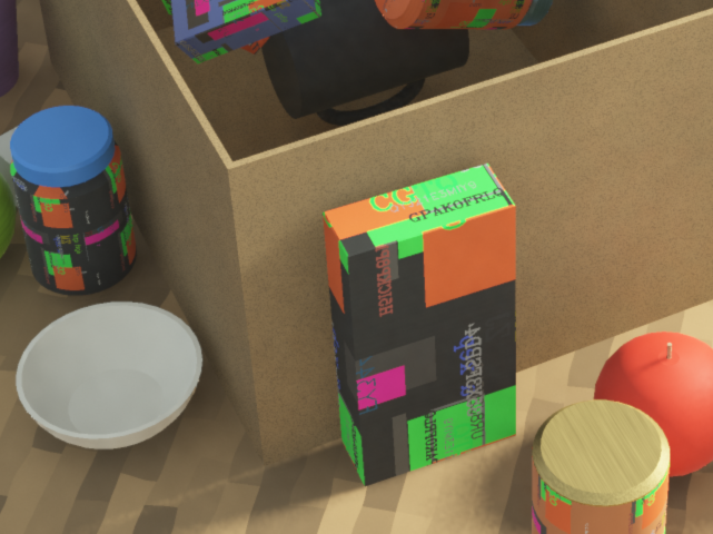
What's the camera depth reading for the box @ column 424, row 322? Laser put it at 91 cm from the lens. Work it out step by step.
Distance from the camera ~ 91.0 cm (given)
So the depth is 91.0 cm.
